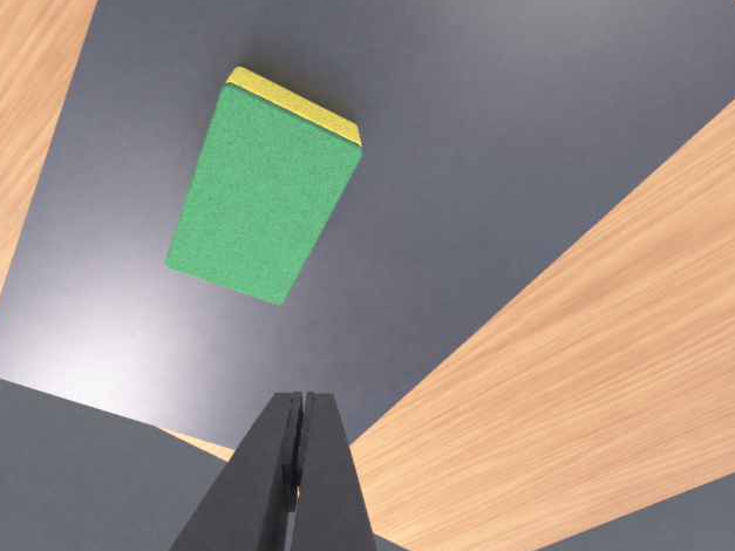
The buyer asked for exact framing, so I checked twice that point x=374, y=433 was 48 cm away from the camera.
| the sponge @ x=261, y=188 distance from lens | 26 cm |
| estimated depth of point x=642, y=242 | 36 cm |
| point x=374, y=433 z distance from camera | 48 cm |
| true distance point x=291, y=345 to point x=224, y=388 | 8 cm |
